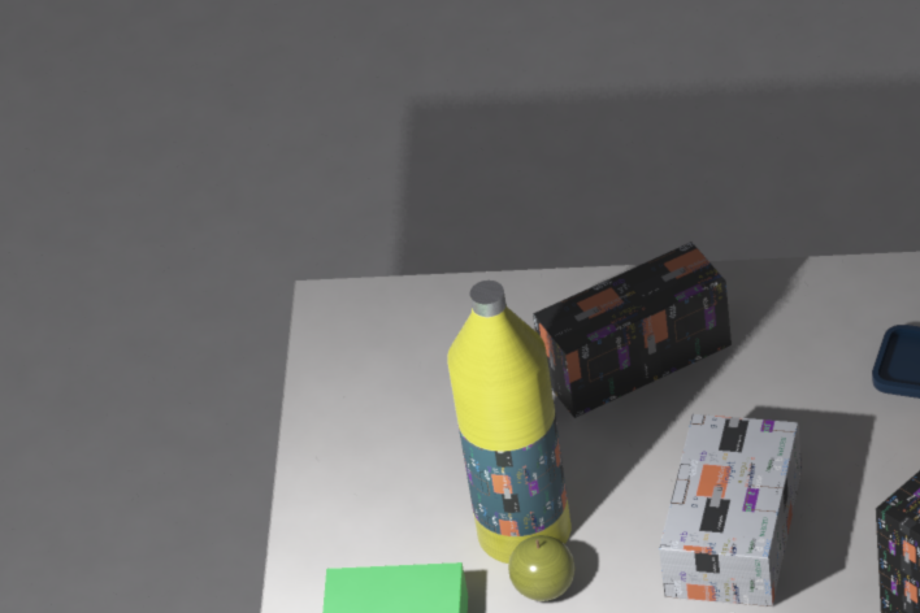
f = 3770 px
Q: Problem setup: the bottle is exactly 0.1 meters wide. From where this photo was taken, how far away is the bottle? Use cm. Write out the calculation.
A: True span = 10.0 cm (from the question)
Endpoints: (458, 428), (553, 412)
Span in the image = √((553 - 458)² + (428 - 412)²) = 96 px
Depth = focal length · true span / span in the image = 3770 · 10.0 / 96 = 392.7 cm
